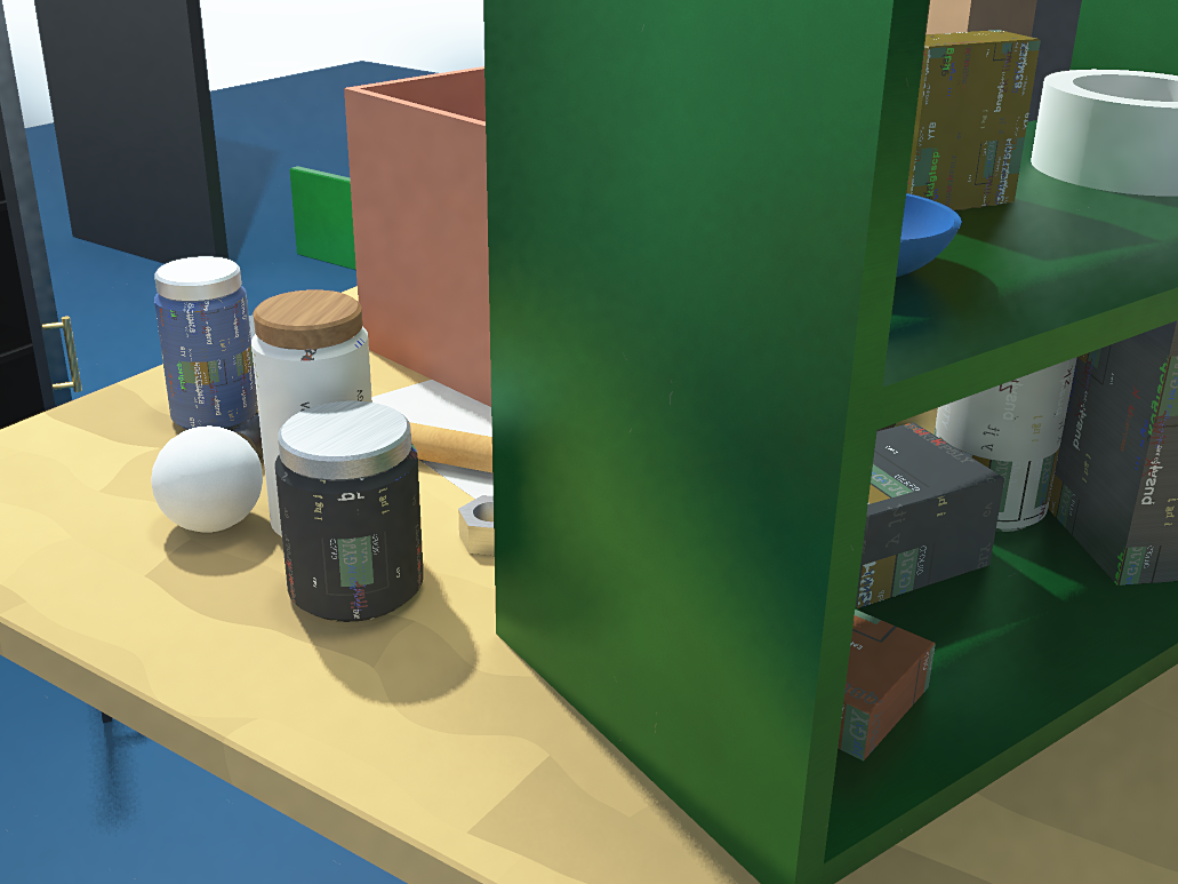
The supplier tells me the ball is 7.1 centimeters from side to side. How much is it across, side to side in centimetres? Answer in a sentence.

I'll go with the given 7.1 centimeters.

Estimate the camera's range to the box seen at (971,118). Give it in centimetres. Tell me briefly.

69.1 centimeters.

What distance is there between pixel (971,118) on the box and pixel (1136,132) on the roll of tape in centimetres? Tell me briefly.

Straight line: 12.3 centimeters.

